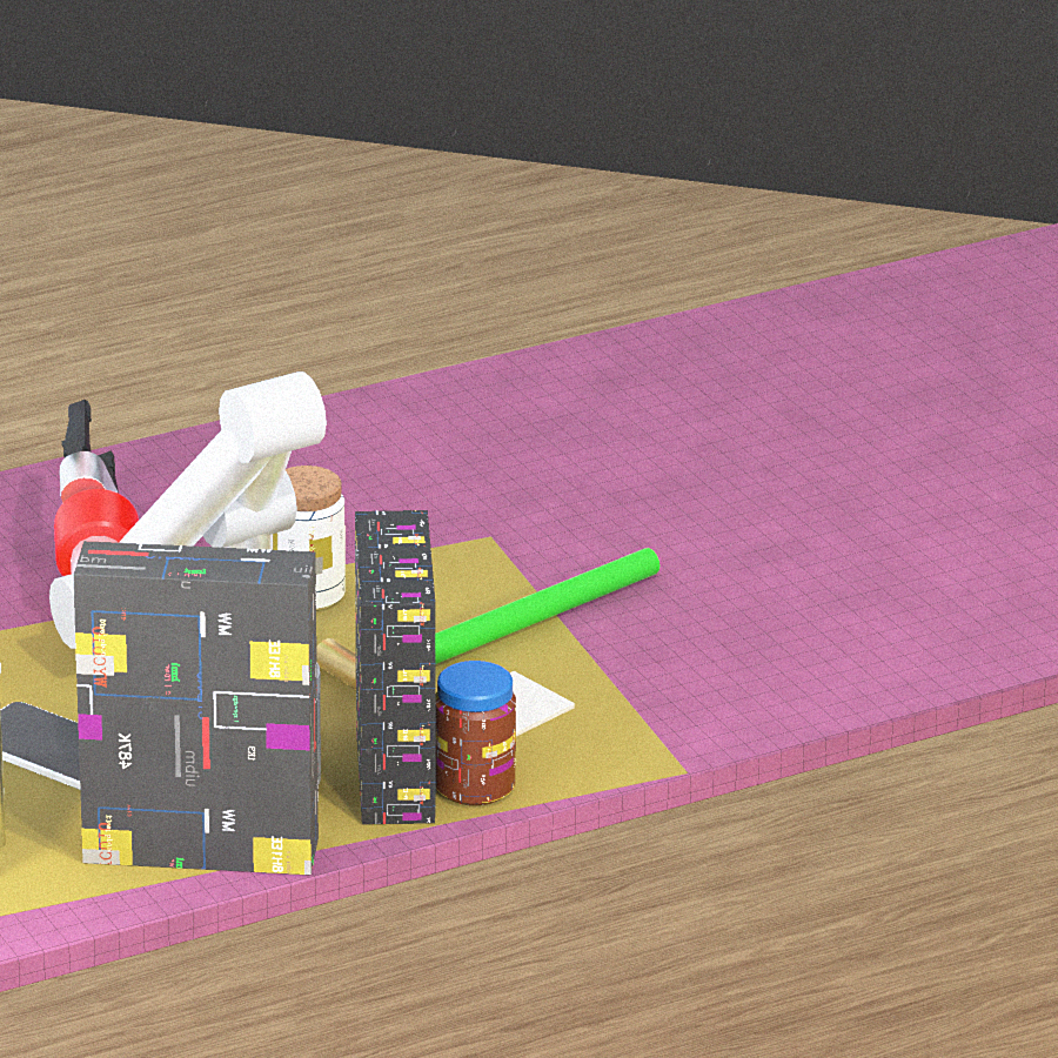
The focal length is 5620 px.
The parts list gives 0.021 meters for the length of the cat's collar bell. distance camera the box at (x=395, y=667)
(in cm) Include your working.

Physical size ≈ 26.1 cm
Edge pixels: (395, 510), (395, 823)
Apparent size = 823 - 510 = 313 px
Distance from the camera = focal length · physical size / apparent size = 5620 · 26.1 / 313 = 468.6 cm
